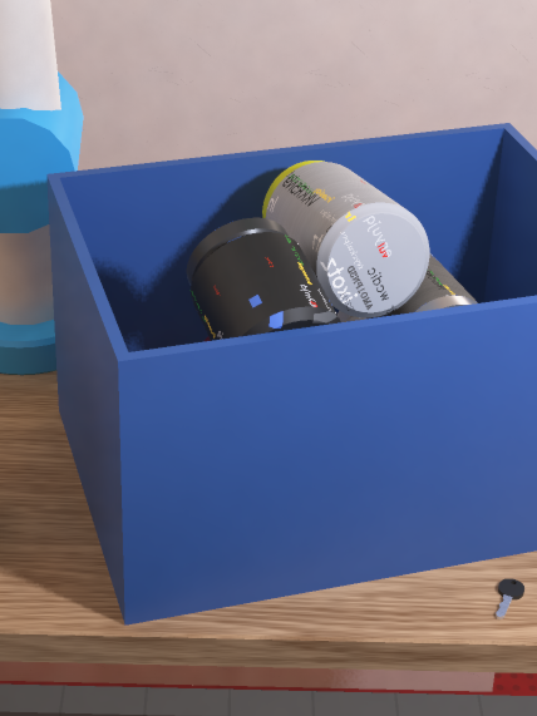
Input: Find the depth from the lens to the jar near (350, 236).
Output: 41.4 in.
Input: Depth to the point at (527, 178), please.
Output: 48 in.
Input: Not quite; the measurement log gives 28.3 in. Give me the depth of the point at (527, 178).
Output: 28.3 in.
